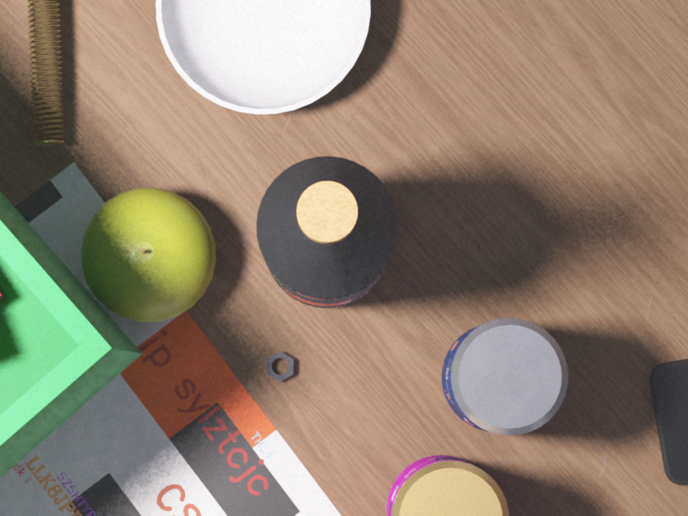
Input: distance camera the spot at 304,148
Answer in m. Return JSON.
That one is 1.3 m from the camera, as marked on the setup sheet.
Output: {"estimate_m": 1.3}
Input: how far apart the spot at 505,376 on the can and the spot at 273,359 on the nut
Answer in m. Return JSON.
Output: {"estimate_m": 0.15}
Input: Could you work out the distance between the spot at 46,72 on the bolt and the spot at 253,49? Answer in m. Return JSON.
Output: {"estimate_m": 0.11}
